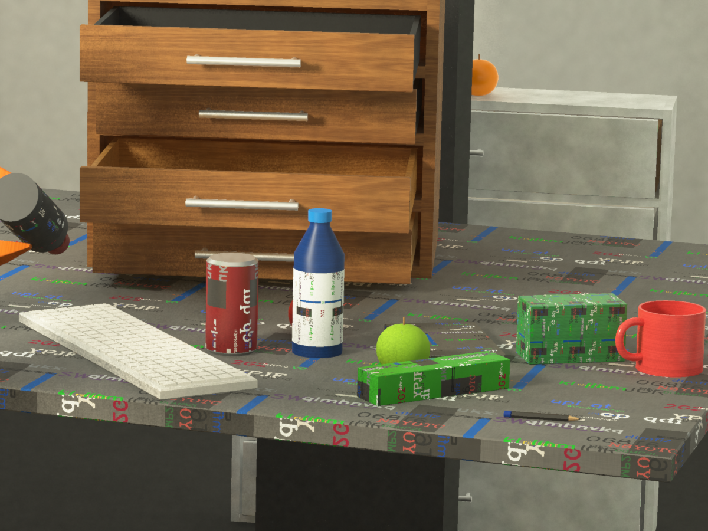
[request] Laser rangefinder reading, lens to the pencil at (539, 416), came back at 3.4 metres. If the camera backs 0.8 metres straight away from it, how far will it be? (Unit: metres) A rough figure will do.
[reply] 4.2 metres
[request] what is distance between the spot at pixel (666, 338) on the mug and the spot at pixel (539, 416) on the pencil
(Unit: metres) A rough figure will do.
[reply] 0.3 metres
